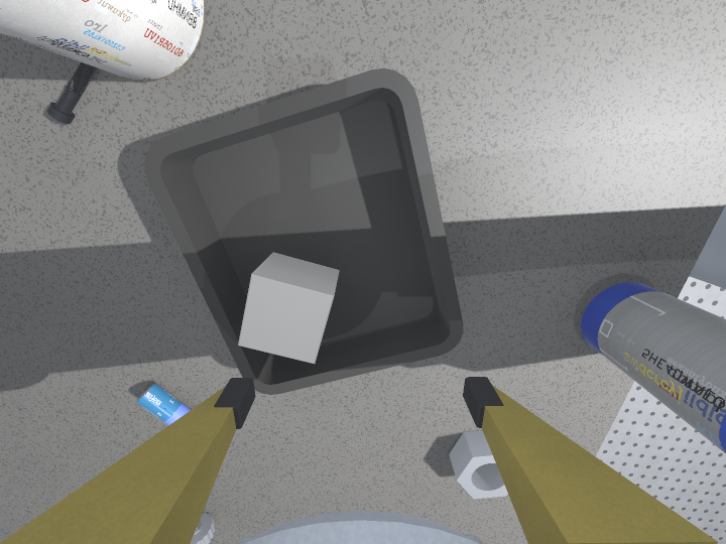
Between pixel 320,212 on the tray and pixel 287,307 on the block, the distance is 5.6 cm.
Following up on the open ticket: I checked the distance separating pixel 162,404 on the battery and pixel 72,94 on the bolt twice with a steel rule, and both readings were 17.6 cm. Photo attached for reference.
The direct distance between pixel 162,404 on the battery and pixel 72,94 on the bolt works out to 17.6 cm.
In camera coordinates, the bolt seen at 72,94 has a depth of 14.9 cm.
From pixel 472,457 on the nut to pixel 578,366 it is 9.1 cm.
